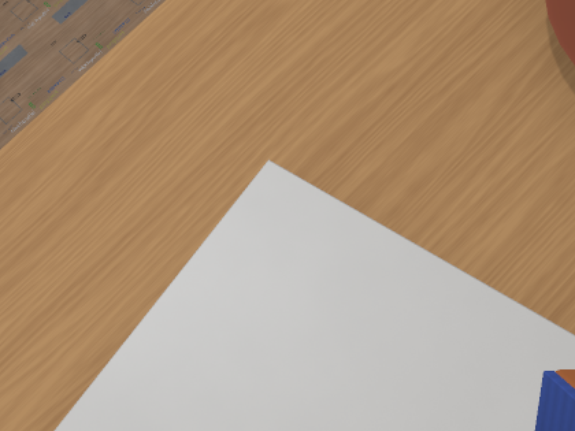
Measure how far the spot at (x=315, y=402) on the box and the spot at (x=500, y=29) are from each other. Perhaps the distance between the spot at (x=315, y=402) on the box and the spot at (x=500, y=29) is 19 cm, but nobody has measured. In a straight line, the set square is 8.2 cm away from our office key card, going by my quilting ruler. approximately 26 cm
